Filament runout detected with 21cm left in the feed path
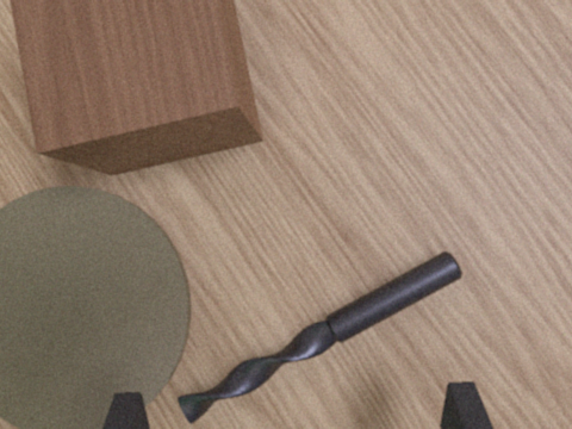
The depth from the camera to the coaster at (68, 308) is 18cm.
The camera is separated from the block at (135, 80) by 14cm.
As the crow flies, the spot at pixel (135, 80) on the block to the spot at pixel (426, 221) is 10cm.
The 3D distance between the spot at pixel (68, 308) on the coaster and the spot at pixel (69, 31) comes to 9cm.
